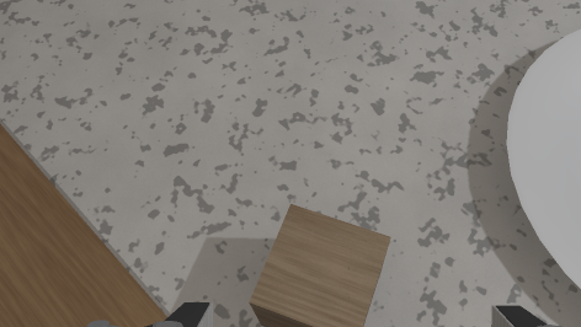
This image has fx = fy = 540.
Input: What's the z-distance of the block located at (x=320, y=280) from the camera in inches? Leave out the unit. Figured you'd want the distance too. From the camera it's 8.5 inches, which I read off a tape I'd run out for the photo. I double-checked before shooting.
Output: 8.5
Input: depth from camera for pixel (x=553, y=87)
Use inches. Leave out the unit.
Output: 11.3
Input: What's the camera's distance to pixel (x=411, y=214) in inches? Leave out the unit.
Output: 10.8
